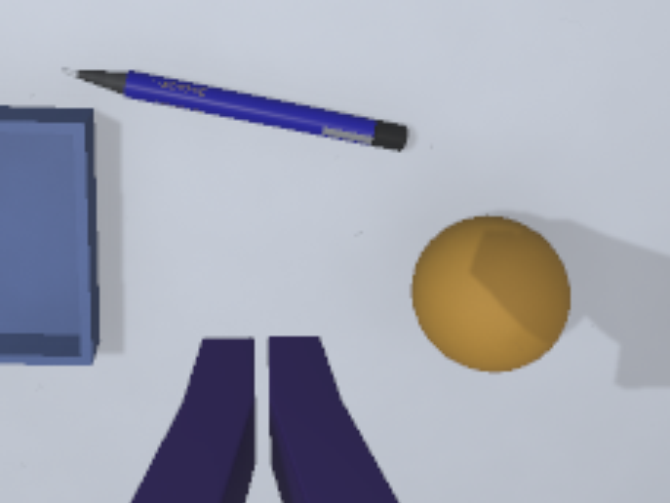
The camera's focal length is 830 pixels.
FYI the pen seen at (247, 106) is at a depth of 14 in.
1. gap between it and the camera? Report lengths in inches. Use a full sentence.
The pen seen at (247, 106) is at a depth of 14 in.
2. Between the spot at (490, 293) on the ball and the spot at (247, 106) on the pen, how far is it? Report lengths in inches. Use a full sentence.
As the crow flies, the spot at (247, 106) on the pen to the spot at (490, 293) on the ball is 5 in.
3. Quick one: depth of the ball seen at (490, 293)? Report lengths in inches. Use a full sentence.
Along the camera's viewing axis, the ball seen at (490, 293) is 13.7 in out.
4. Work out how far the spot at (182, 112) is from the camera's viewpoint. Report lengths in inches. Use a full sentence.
In camera coordinates, the spot at (182, 112) has a depth of 14.4 in.
